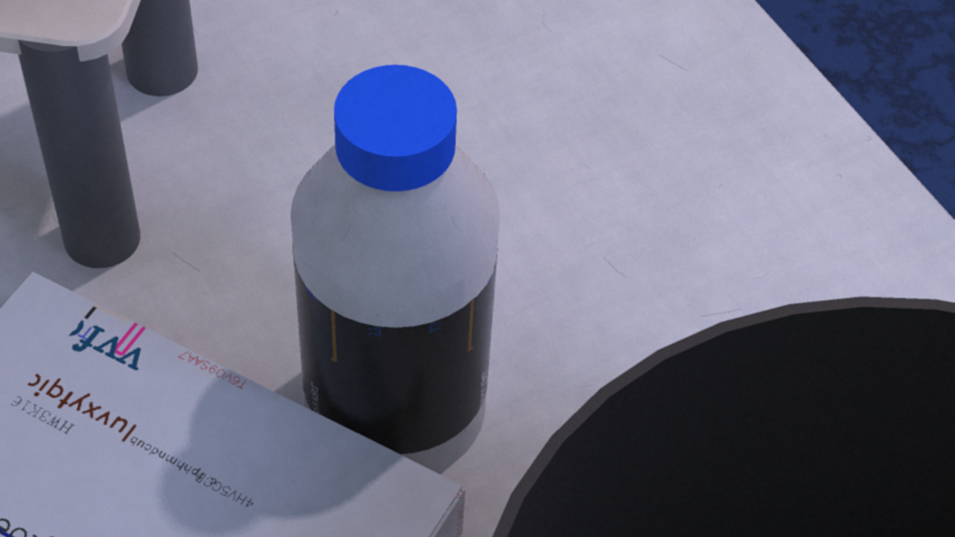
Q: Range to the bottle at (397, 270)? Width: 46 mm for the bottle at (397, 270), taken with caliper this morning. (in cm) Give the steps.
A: Physical size ≈ 4.6 cm (from the question)
Endpoints: (294, 260), (494, 273)
Size in pixels = sqrt((494 - 294)^2 + (273 - 260)^2) = 200 px
Focal length ≈ 1820 px
Depth = focal length * physical size / size in pixels = 1820 * 4.6 / 200 = 41.9 cm
